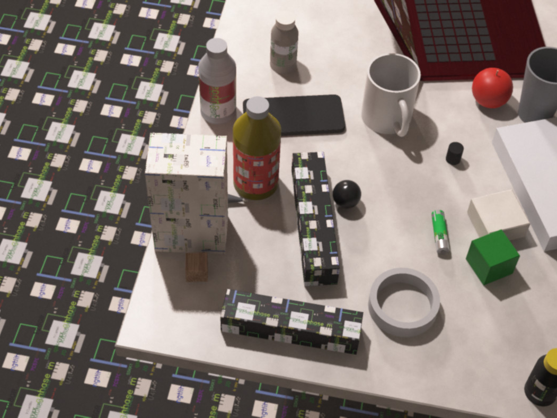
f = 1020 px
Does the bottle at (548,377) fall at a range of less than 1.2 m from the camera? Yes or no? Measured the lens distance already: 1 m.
Yes
